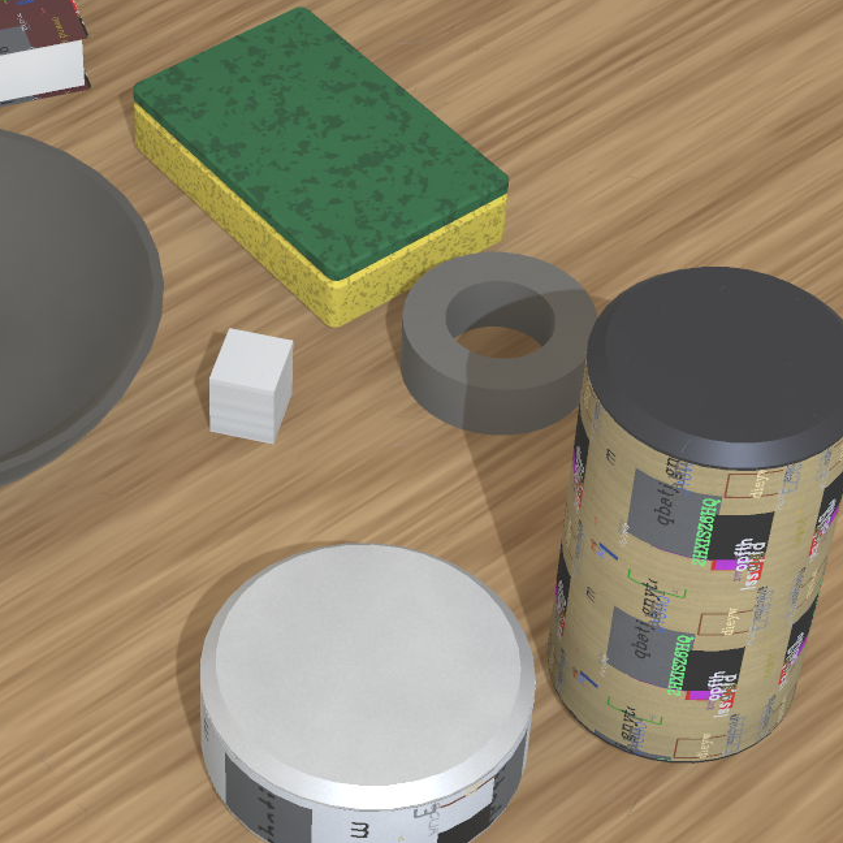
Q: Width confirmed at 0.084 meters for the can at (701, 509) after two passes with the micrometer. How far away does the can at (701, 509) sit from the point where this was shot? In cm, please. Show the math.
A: Actual span ≈ 8.4 cm (your figure)
Edge pixels: (568, 496), (833, 534)
Span in pixels = sqrt((833 - 568)^2 + (534 - 496)^2) = 268 px
Focal length ≈ 2740 px
Depth = focal length * actual span / span in pixels = 2740 * 8.4 / 268 = 85.9 cm
